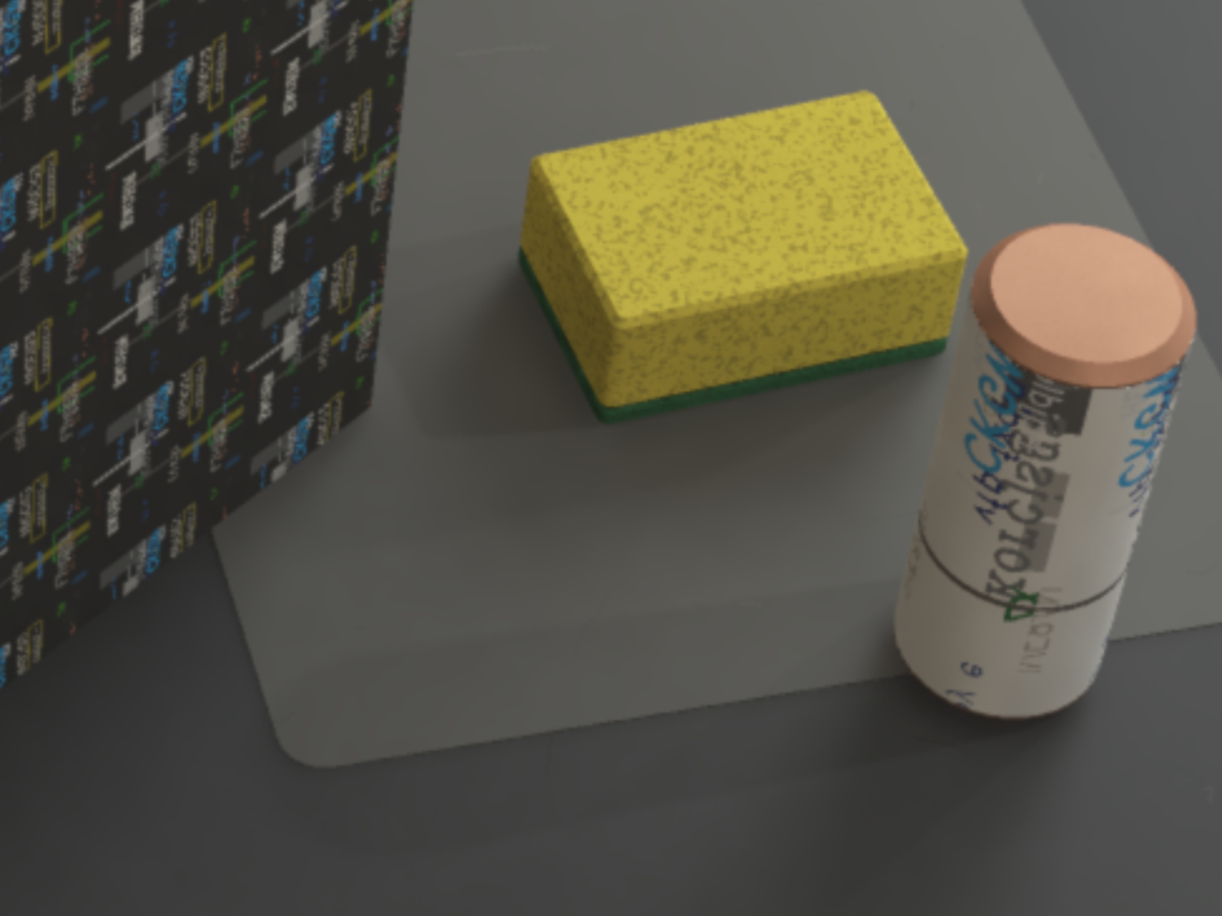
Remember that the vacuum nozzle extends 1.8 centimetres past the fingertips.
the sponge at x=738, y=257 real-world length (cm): 11.1
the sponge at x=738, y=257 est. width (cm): 7.5
